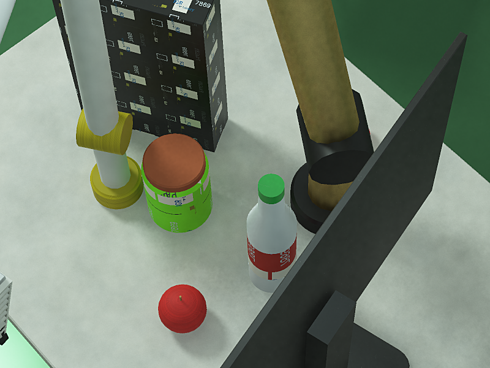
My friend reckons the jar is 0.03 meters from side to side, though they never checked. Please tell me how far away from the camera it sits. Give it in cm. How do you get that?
True size ≈ 8.2 cm
Endpoints: (144, 186), (210, 179)
Size in the image = √((210 - 144)² + (186 - 179)²) = 66 px
Focal length ≈ 1230 px
Depth = focal length · true size / size in the image = 1230 · 8.2 / 66 = 152.8 cm
